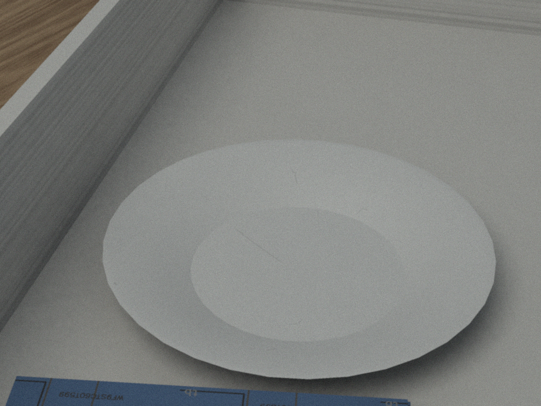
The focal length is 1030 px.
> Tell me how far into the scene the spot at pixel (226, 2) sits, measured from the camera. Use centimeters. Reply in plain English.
Estimated at 63 cm.
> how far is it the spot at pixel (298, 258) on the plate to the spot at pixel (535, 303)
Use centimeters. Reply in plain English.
About 9.4 cm, straight-line.
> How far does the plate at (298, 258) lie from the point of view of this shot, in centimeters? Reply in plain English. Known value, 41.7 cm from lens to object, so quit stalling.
You said it's 41.7 cm.
